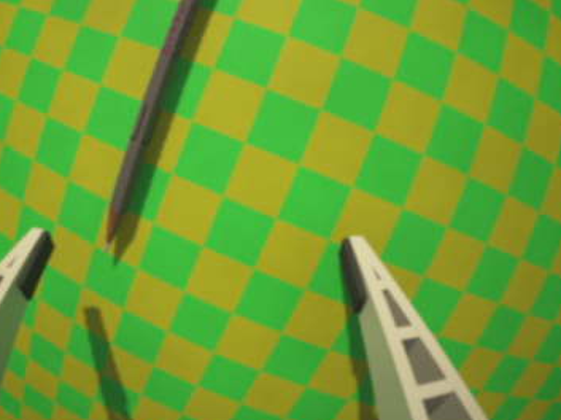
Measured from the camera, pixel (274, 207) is 11 cm away.
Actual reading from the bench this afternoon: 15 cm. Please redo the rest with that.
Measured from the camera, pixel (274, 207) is 15 cm away.
